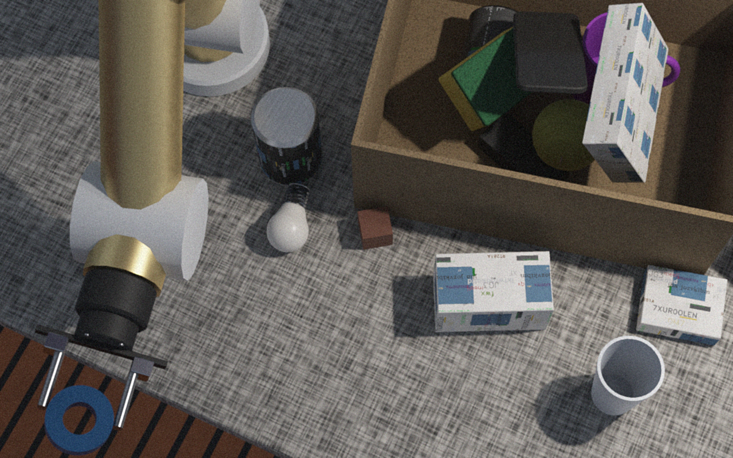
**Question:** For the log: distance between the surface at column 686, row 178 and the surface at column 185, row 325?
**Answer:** Approximately 0.6 metres

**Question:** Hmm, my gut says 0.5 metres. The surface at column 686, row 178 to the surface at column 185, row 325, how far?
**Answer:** Approximately 0.6 metres

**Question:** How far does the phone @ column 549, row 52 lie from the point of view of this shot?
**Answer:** Approximately 1.36 metres

